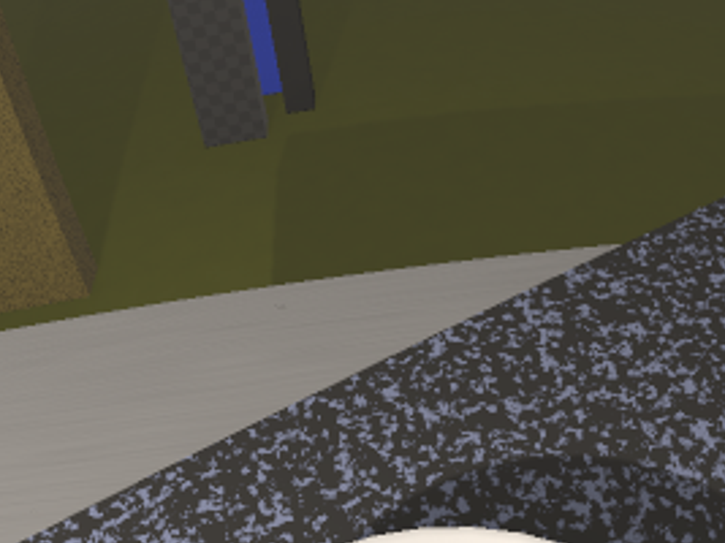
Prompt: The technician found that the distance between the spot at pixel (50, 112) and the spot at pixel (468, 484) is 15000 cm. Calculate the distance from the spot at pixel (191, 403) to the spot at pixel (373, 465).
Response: 7.8 cm.

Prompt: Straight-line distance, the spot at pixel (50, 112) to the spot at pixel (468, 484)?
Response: I think there's been a mix-up: it looks like 259.4 cm, not 15000 cm.

